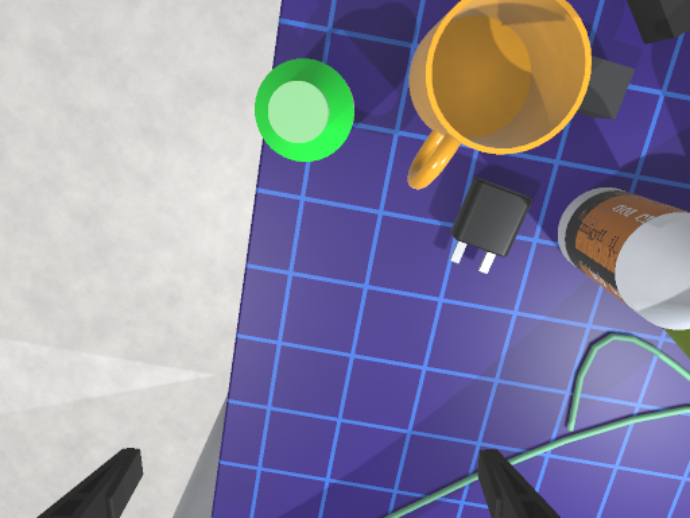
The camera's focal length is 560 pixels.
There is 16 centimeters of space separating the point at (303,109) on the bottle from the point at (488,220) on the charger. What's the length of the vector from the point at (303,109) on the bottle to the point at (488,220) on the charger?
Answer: 16 centimeters
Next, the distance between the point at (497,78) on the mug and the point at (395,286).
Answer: 15.8 centimeters
